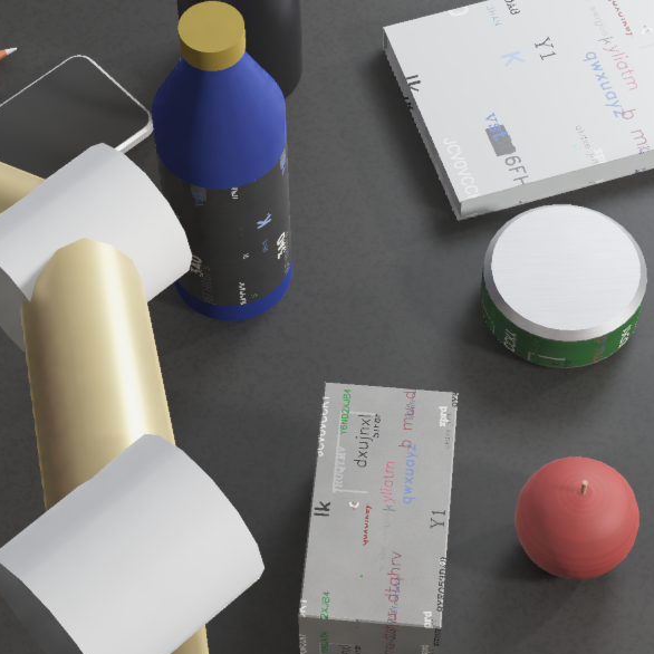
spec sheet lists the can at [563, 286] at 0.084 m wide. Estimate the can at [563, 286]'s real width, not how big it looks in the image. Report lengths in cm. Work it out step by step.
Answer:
True span: about 8.4 cm (from the question)
So the width is 8.4 cm.
